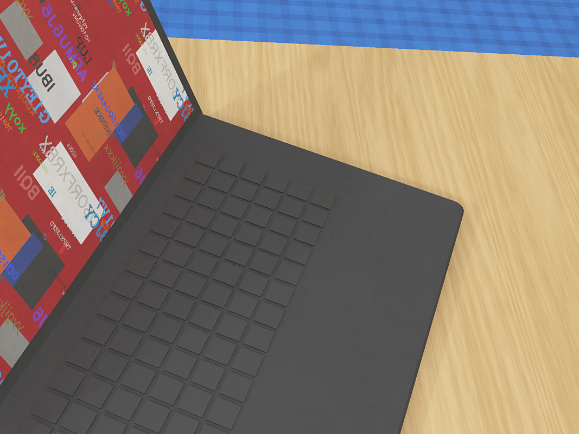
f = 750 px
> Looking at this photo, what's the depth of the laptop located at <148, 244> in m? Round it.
0.52 m
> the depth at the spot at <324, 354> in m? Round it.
0.48 m
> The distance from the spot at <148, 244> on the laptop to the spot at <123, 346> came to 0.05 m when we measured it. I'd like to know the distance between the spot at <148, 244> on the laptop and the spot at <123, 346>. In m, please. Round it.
0.05 m
